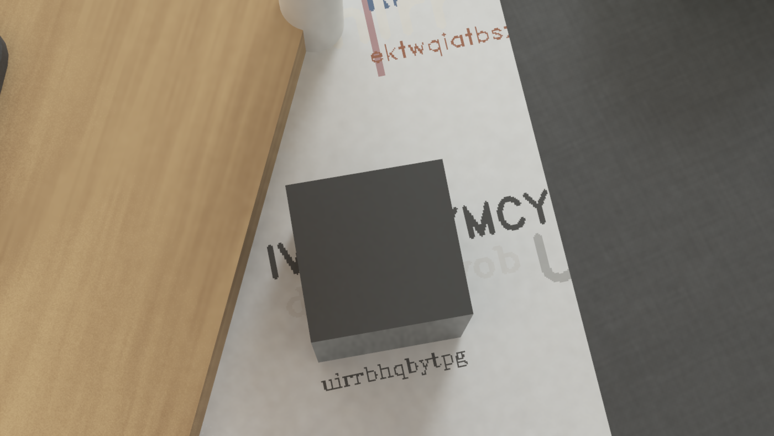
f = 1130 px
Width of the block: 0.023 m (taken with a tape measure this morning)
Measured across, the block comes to 0.023 m.
